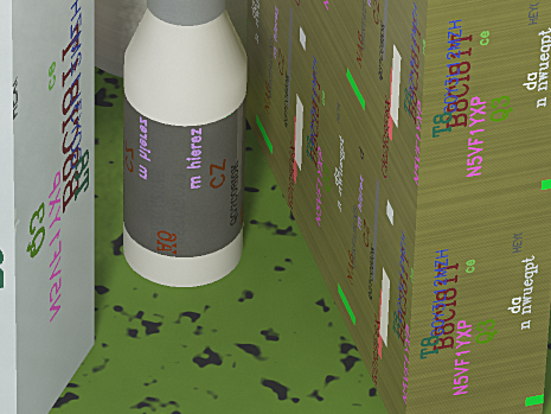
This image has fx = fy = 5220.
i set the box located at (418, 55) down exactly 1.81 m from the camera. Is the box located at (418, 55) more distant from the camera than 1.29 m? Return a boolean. true
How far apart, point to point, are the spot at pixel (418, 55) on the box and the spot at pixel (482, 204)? 0.07 m
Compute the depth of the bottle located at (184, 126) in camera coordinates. 1.94 m
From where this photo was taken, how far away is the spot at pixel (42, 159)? 1.85 m
